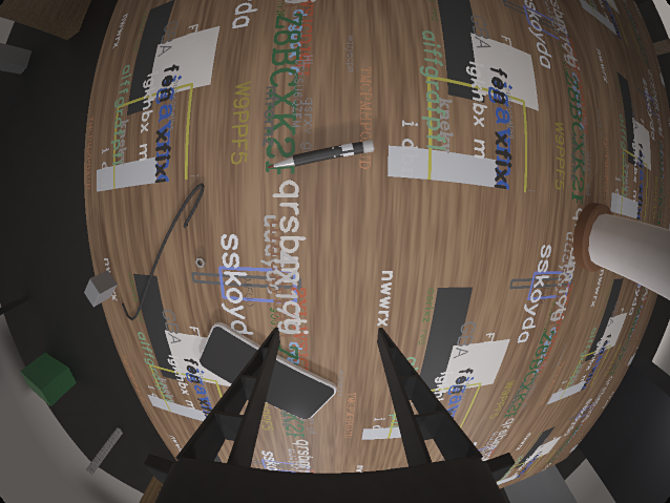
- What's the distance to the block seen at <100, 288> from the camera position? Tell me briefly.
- 22.1 cm.
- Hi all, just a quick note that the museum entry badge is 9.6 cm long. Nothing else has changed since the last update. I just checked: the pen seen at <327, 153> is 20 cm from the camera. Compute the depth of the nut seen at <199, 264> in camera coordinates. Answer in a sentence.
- The depth is 23.2 cm.
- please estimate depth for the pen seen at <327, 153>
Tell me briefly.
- Depth: 20 cm.
